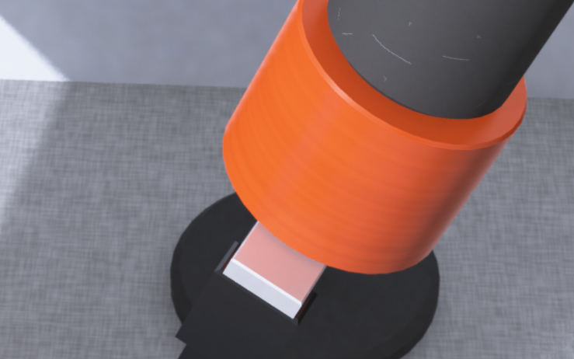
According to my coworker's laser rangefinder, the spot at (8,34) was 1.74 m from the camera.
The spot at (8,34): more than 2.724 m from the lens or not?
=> no
